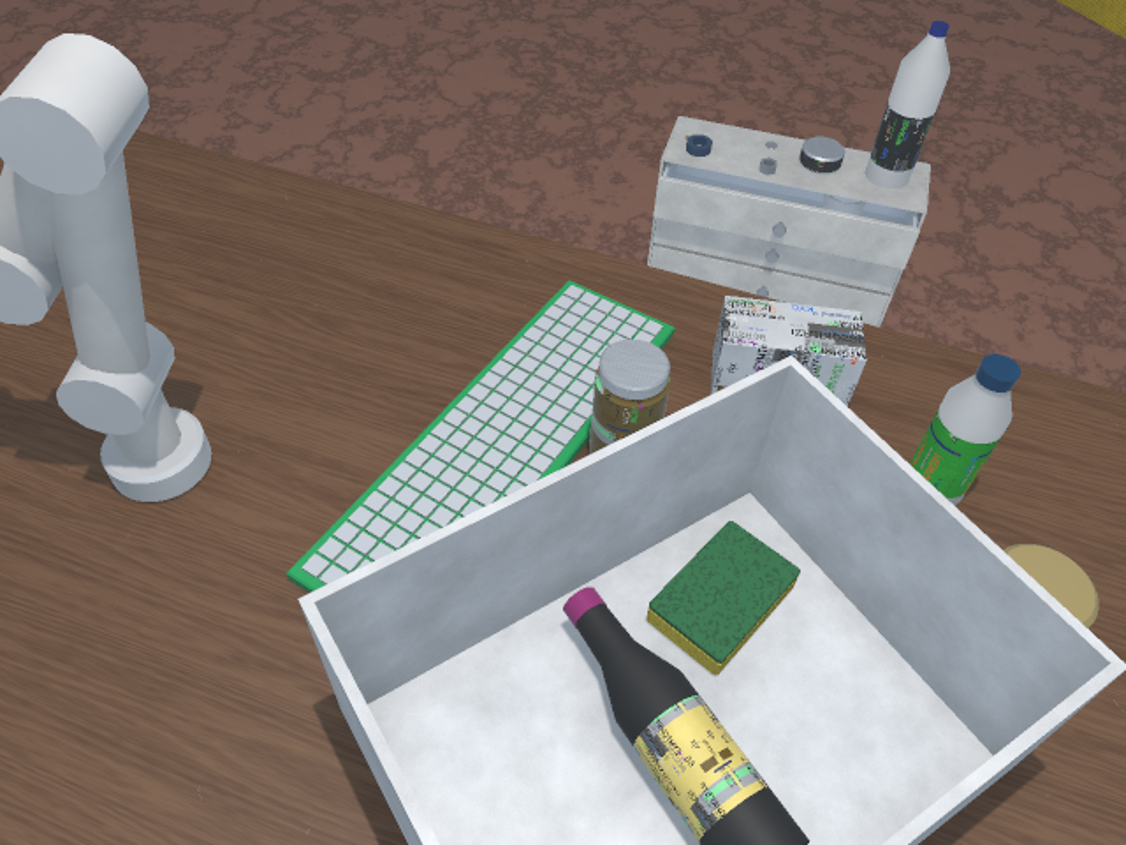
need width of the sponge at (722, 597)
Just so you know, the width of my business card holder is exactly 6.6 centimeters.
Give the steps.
Depth ≈ 72.6 cm
Edges: (686, 563), (759, 626)
Apparent size = √((759 − 686)² + (626 − 563)²) = 96 px
Focal length ≈ 920 px
True size = depth × apparent size ÷ focal length = 72.6 × 96 ÷ 920 = 7.6 cm
